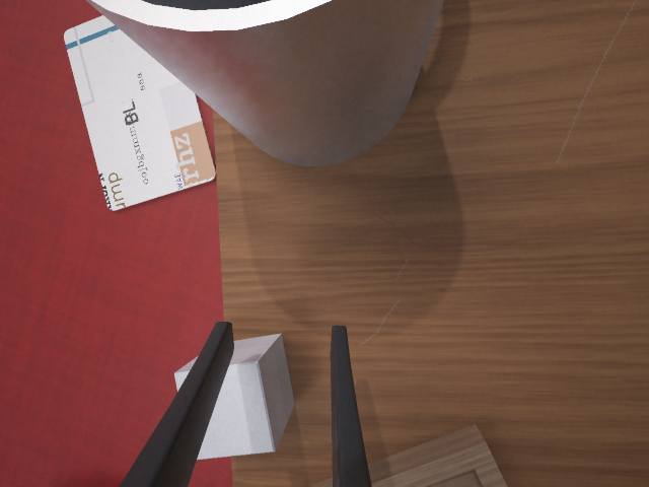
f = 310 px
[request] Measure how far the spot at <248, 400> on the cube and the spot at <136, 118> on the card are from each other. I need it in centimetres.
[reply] 12.8 cm
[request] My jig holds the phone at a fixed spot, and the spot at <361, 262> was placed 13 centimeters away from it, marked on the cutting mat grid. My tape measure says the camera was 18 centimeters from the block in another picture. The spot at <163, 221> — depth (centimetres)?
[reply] 14.2 cm
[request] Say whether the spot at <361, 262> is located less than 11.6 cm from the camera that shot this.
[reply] no
